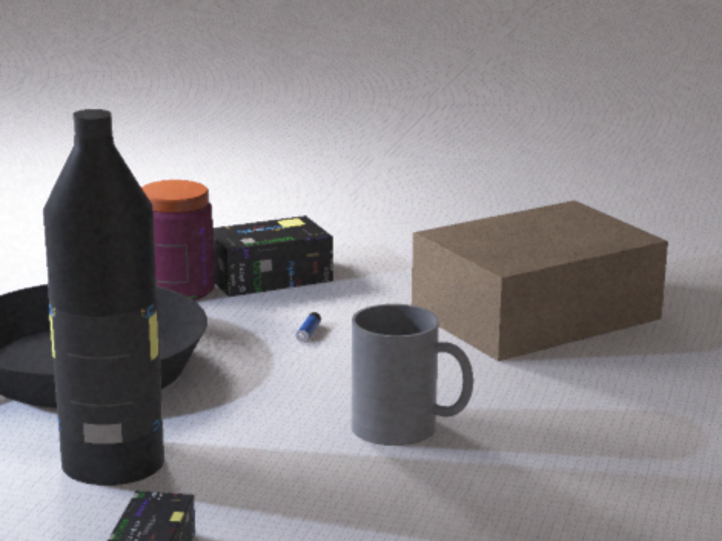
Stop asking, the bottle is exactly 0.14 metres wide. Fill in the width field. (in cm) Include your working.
True size ≈ 14.0 cm (from the question)
No estimate is needed, so the answer is 14.0 cm.
